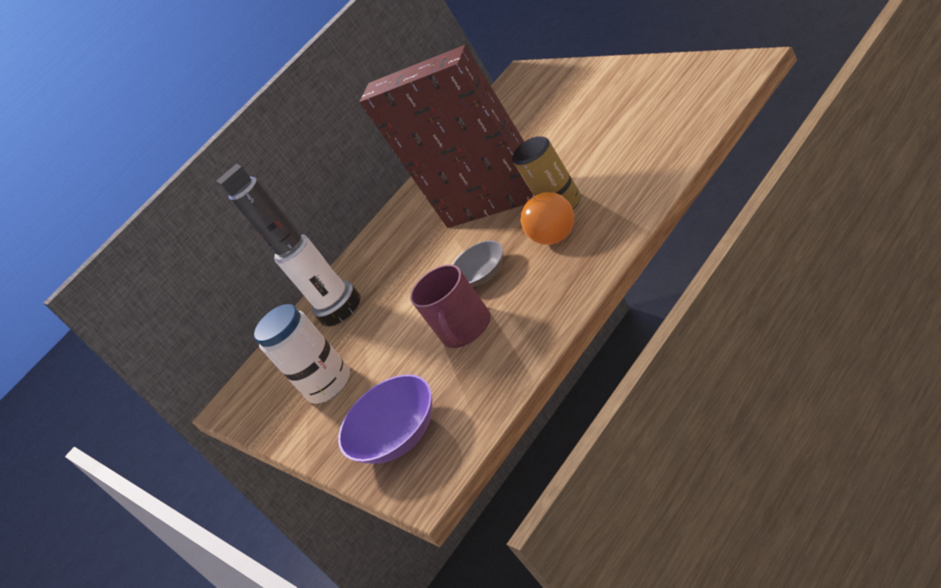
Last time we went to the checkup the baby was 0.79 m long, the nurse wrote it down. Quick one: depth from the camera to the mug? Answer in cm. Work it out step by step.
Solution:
Actual span ≈ 8.4 cm
Edge pixels: (428, 323), (473, 289)
Apparent span = √((473 - 428)² + (323 - 289)²) = 56 px
Focal length ≈ 1070 px
Distance from the camera = focal length · actual span / apparent span = 1070 · 8.4 / 56 = 160.5 cm
